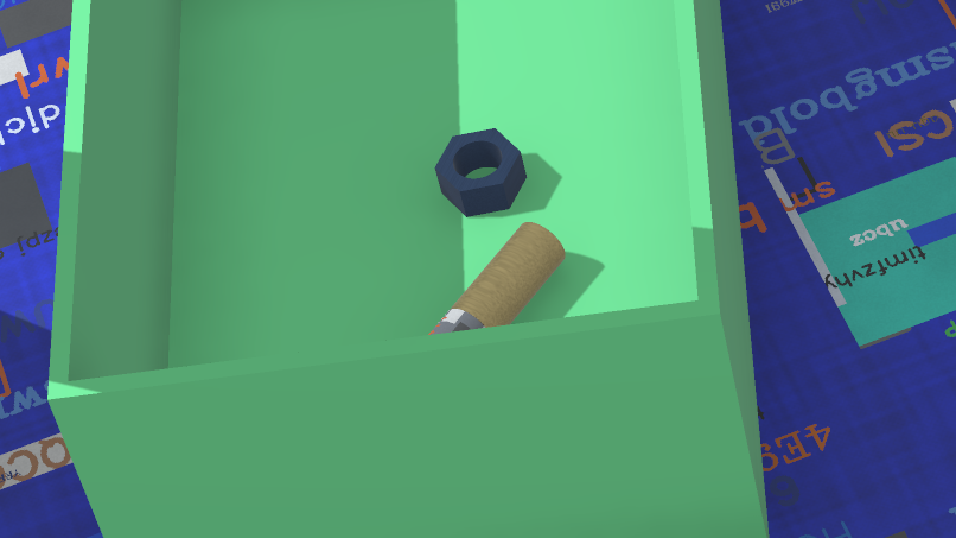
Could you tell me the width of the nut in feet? approximately 0.1 feet
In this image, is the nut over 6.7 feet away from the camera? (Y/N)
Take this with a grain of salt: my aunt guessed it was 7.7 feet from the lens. N
